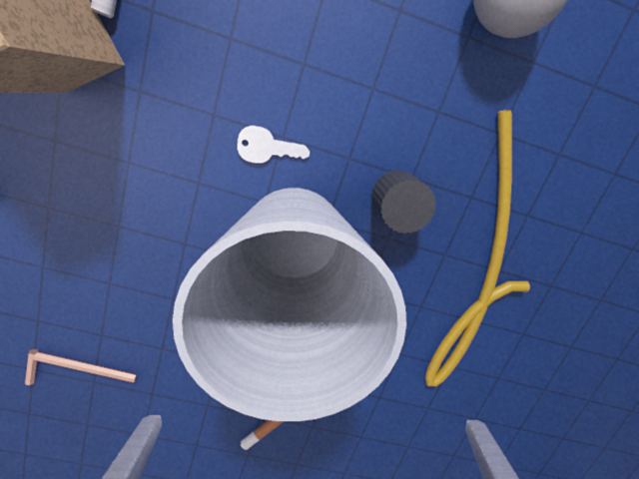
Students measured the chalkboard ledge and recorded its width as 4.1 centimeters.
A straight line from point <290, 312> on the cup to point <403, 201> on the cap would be 8.2 centimeters long.
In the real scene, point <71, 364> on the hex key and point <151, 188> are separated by 12.9 centimeters, point to point.
